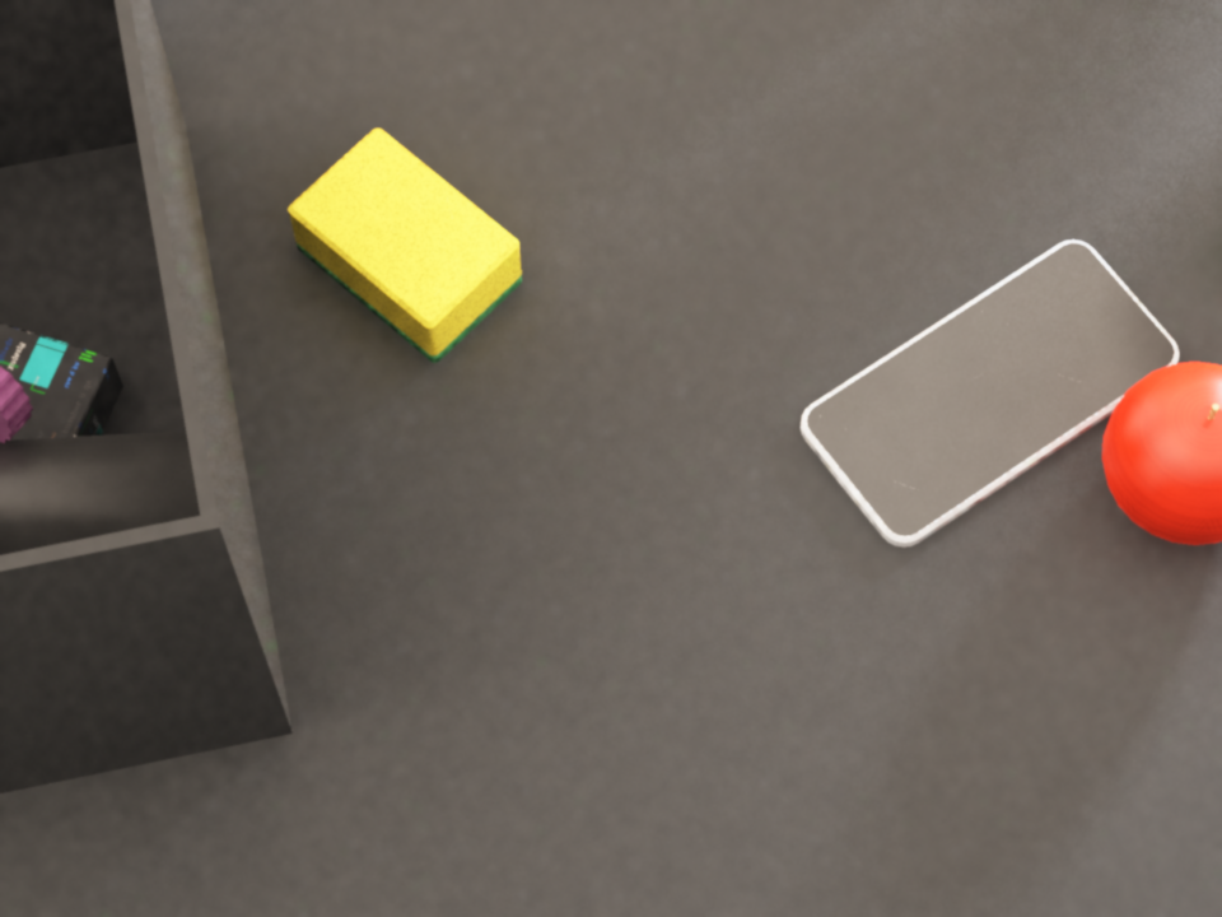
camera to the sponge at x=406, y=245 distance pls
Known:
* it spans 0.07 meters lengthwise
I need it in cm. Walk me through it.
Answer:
Physical size: about 7.0 cm (given)
Opposite edges: (324, 175), (488, 312)
Size in the image = sqrt((488 - 324)^2 + (312 - 175)^2) = 214 px
Focal length: about 2770 px
Distance from the camera = focal length * physical size / size in the image = 2770 * 7.0 / 214 = 90.6 cm
